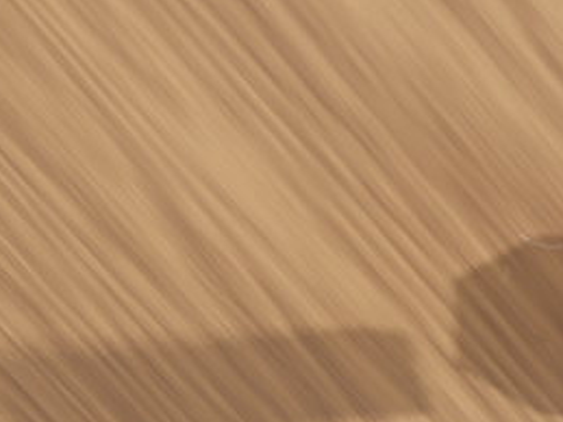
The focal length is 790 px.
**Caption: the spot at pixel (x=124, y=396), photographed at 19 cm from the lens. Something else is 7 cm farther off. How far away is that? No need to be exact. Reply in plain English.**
That comes to 26 cm.

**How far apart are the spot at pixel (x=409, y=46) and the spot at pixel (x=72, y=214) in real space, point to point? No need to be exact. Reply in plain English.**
The segment joining the spot at pixel (x=409, y=46) and the spot at pixel (x=72, y=214) has a length of 8 cm.

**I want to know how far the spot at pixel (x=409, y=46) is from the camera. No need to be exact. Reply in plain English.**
The depth at the spot at pixel (x=409, y=46) is 14 cm.

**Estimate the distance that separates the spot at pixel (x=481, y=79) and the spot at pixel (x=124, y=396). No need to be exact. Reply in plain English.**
The spot at pixel (x=481, y=79) and the spot at pixel (x=124, y=396) are 11 cm apart.

